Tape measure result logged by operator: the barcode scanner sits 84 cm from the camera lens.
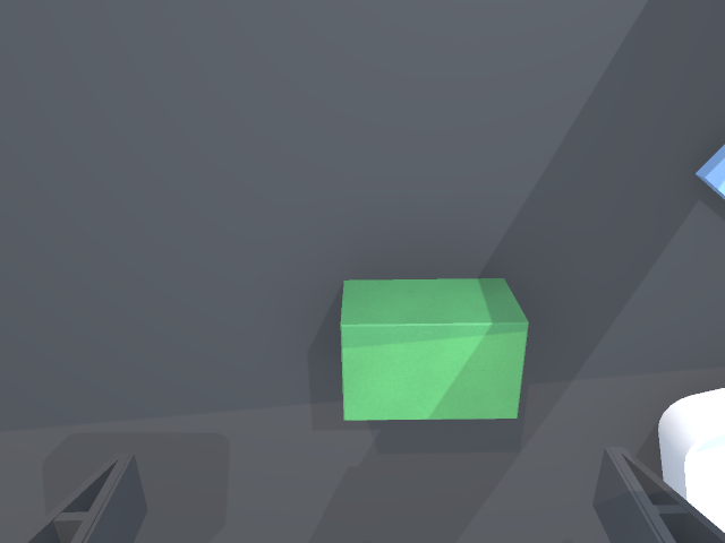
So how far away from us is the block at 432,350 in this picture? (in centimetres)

about 18.6 cm

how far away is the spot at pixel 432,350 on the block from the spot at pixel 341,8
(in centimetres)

about 11.6 cm

